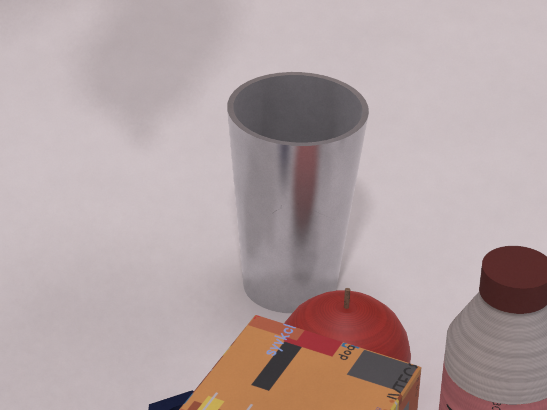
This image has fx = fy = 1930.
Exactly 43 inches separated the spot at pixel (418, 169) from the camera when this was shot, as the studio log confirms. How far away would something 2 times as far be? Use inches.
86 inches
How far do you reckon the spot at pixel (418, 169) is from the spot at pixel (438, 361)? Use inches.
6.8 inches
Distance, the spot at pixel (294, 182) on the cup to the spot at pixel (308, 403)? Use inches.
10.6 inches
